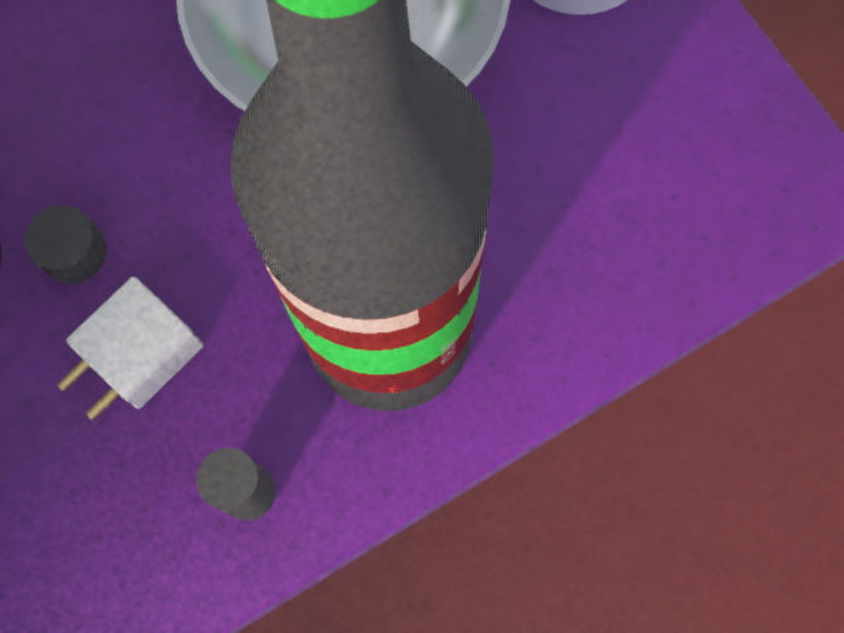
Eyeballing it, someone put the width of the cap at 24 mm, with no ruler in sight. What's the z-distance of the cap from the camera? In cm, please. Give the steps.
True size ≈ 3.7 cm
Endpoints: (36, 215), (95, 274)
Apparent size = √((95 − 36)² + (274 − 215)²) = 83 px
Focal length ≈ 1050 px
Depth = focal length × true size / apparent size = 1050 × 3.7 / 83 = 46.8 cm
